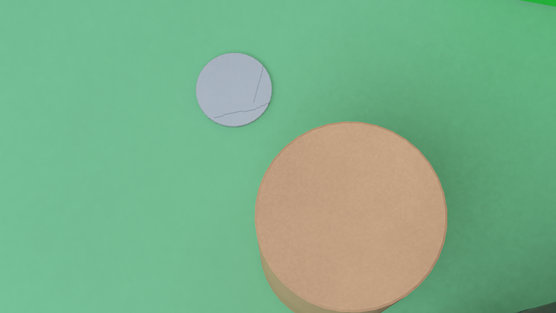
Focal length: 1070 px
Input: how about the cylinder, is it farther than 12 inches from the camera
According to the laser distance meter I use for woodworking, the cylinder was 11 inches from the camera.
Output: No.
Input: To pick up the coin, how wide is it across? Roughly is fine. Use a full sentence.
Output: The span of the coin from edge to edge is 1 inch.
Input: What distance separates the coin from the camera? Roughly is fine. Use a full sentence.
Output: Along the camera's viewing axis, the coin is 14 inches out.
